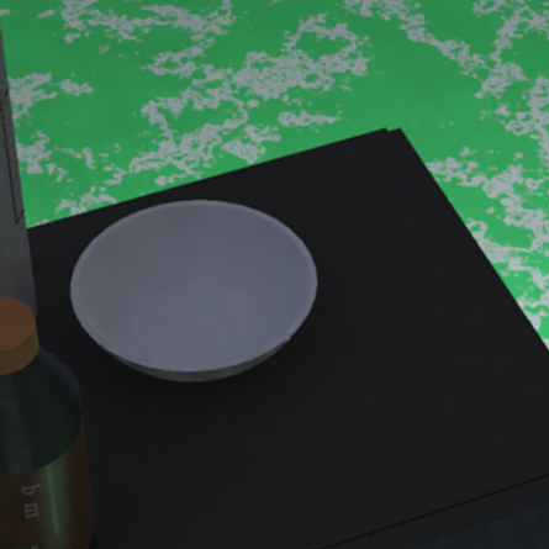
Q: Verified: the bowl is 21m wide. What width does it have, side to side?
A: That 21m doesn't fit this picture. I'd estimate 0.11m.
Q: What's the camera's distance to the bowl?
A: 1.21m
